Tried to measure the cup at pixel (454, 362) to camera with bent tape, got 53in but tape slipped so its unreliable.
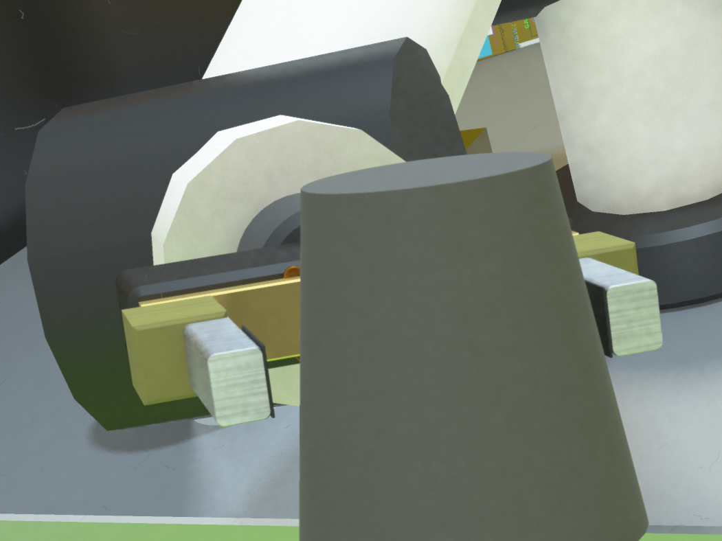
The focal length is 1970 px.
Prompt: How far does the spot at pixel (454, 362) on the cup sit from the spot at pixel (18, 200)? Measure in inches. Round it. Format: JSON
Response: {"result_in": 34}

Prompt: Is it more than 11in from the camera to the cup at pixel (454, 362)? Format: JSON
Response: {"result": true}

